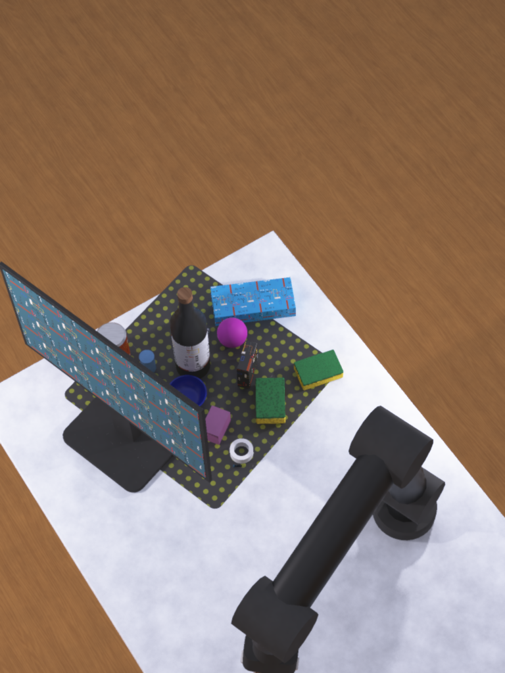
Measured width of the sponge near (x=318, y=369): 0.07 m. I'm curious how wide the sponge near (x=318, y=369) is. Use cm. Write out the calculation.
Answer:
Real span = 7.0 cm (your figure)
Answer: 7.0 cm
